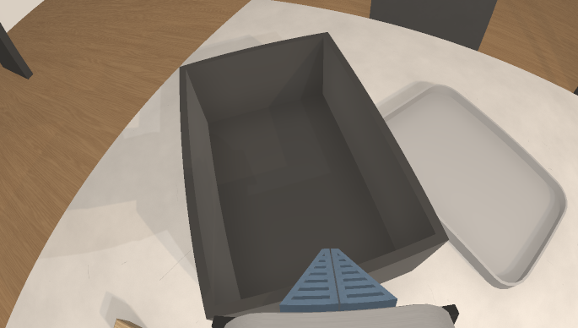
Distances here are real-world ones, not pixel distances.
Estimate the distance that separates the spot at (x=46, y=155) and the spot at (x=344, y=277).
166 cm.
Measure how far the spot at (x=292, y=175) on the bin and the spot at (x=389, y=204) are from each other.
10 cm.
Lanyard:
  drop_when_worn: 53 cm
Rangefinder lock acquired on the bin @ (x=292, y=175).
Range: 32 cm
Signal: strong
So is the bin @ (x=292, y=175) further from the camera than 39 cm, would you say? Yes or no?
No.
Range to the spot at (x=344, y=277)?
12 cm.
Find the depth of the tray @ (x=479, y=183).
29 cm.
